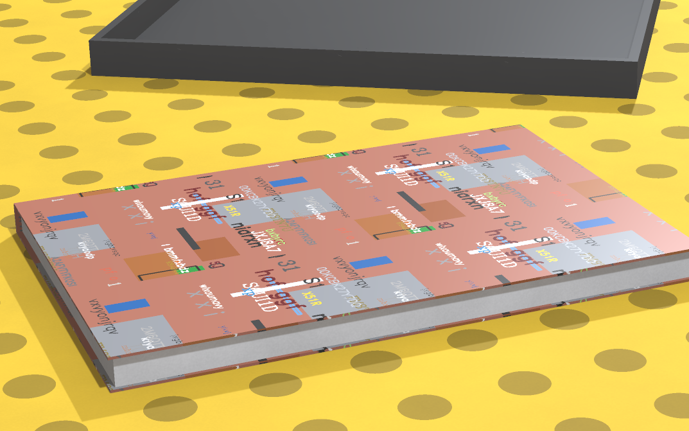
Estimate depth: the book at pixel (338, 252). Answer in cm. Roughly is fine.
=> 66 centimetres
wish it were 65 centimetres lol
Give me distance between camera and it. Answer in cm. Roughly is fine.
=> 66 centimetres
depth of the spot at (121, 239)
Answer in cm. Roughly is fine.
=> 68 centimetres
